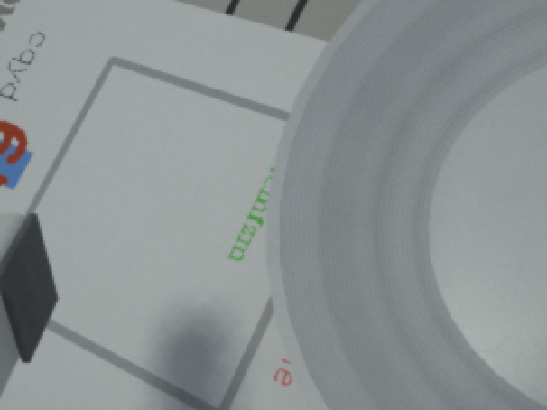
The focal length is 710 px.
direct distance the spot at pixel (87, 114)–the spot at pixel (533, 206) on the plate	124 millimeters
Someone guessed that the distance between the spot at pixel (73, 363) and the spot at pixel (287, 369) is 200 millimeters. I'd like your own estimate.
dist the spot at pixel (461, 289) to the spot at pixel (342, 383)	34 millimeters
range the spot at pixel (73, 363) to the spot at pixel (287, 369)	57 millimeters
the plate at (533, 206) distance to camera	150 millimeters
